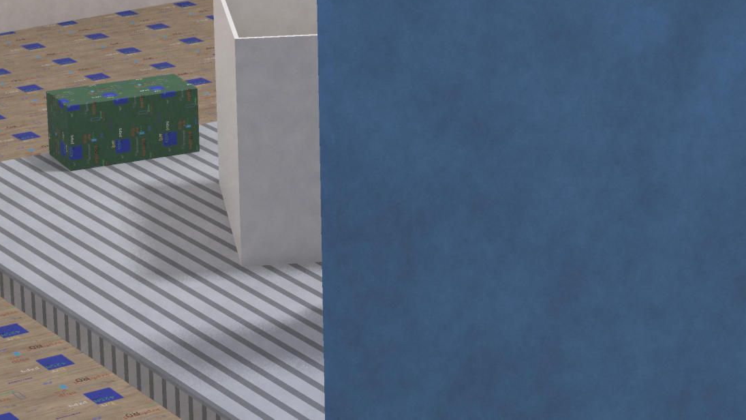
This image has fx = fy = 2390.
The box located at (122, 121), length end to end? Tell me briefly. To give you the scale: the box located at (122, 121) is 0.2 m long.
It's 0.2 m long.
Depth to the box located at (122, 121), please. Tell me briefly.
3.17 m from the camera.
